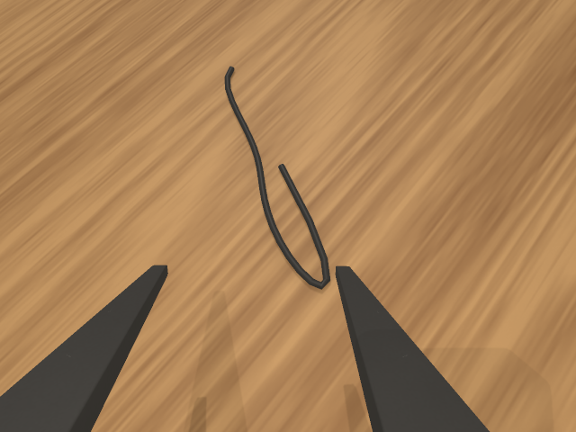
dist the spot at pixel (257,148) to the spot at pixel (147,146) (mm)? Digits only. 71
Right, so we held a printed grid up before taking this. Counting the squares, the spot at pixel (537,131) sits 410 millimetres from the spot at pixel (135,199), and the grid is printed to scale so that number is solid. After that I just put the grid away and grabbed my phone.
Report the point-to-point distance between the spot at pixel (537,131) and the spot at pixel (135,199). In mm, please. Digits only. 410
